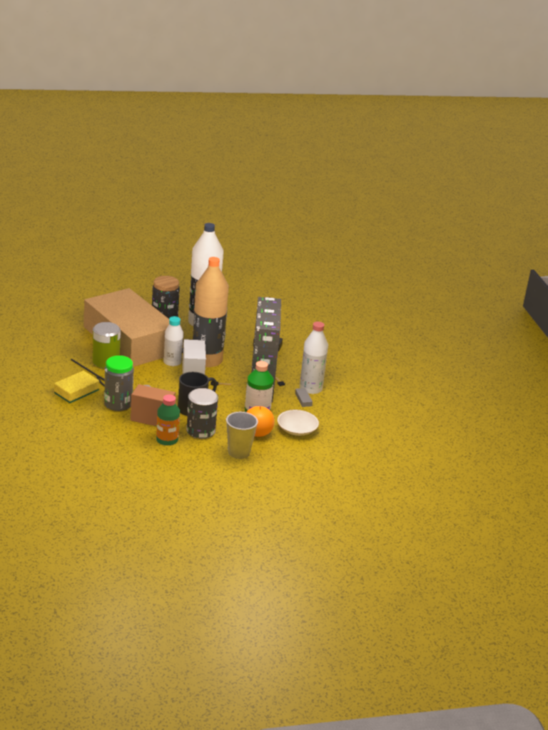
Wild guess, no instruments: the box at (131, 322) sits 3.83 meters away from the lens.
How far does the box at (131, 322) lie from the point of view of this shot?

3.38 meters

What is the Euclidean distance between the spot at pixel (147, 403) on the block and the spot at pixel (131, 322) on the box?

0.37 meters

